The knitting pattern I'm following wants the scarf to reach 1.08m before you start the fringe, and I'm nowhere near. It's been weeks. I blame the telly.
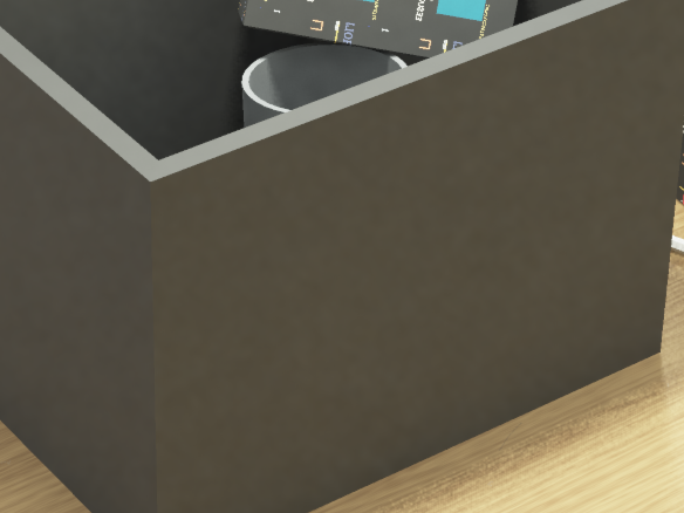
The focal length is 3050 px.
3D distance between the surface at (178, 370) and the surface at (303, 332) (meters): 0.07
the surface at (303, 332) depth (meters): 1.36
